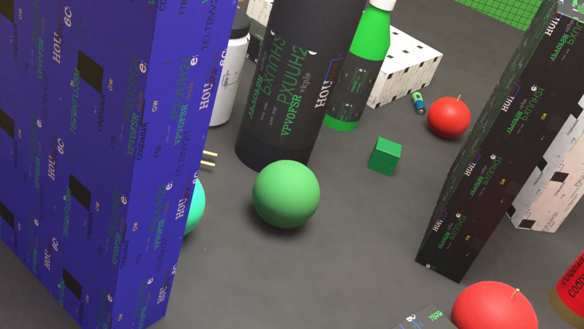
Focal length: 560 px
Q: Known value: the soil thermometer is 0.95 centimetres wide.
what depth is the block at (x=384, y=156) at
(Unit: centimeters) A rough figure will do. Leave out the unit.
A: 68
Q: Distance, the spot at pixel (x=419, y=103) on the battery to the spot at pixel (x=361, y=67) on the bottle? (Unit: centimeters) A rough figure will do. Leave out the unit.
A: 20
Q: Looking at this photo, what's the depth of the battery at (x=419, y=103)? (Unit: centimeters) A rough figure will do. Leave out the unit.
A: 86
